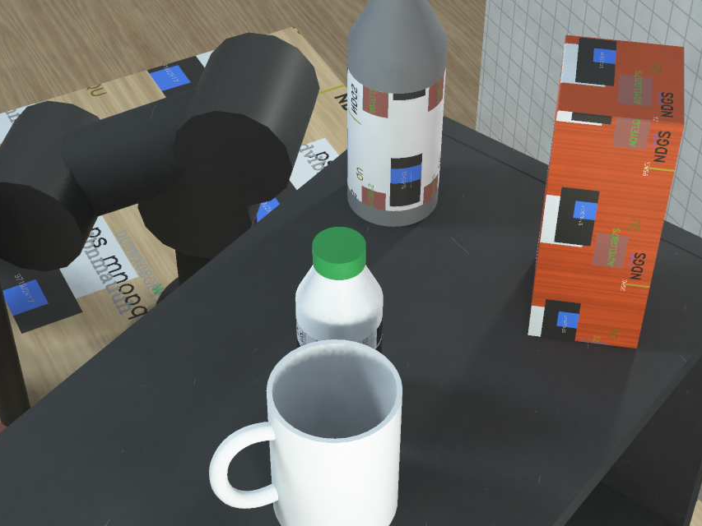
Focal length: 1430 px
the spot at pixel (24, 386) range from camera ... 1.247 m
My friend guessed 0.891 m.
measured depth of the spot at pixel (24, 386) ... 1.247 m
